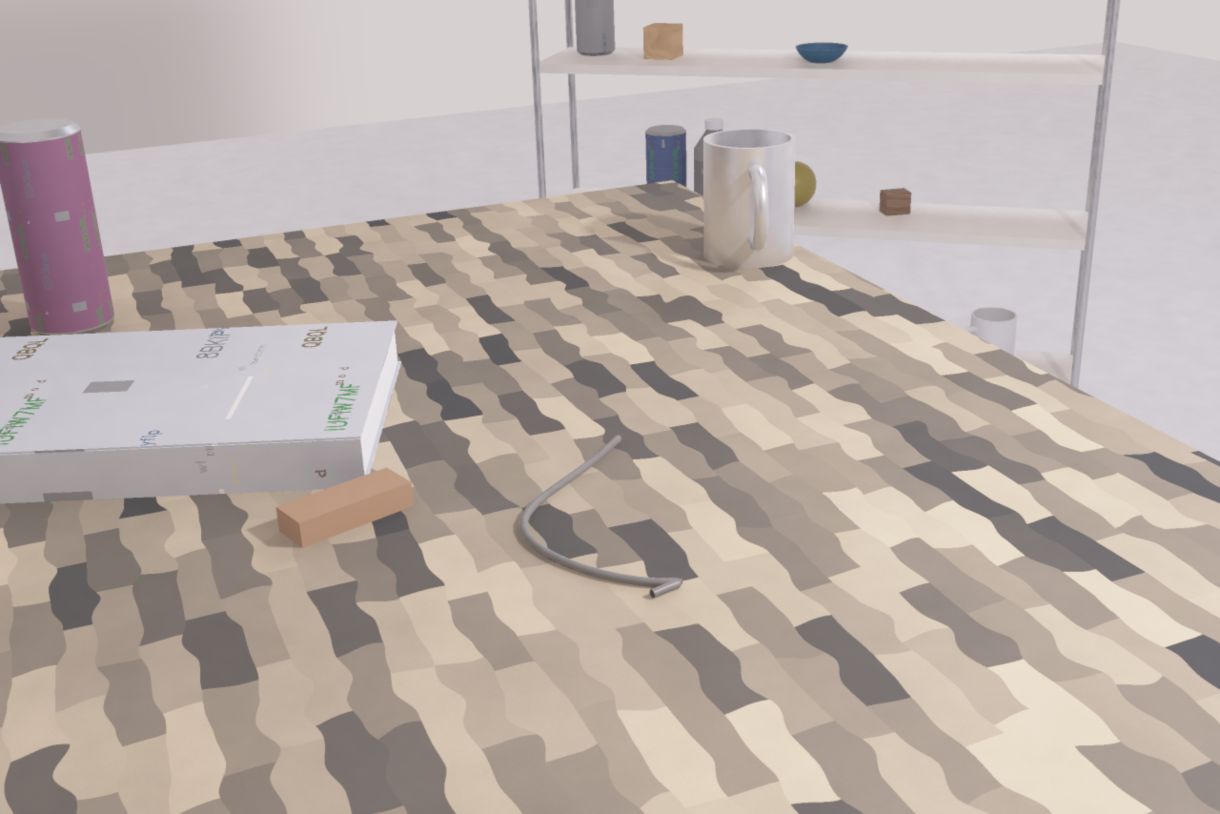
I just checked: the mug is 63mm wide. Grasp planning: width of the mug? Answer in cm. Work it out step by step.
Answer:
True size ≈ 6.3 cm (given)
There's nothing to calculate: the width is 6.3 cm.
